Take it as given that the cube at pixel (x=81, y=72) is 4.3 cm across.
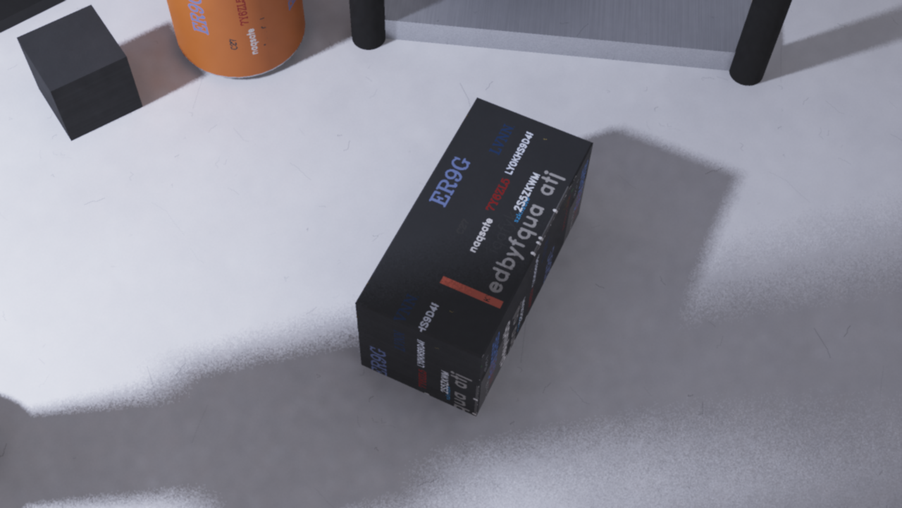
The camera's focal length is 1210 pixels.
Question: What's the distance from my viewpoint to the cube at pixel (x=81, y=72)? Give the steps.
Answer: Real size ≈ 4.3 cm, as given
Endpoints: (40, 90), (122, 51)
Apparent size = √((122 − 40)² + (90 − 51)²) = 91 px
Distance = focal length × real size / apparent size = 1210 × 4.3 / 91 = 57.2 cm
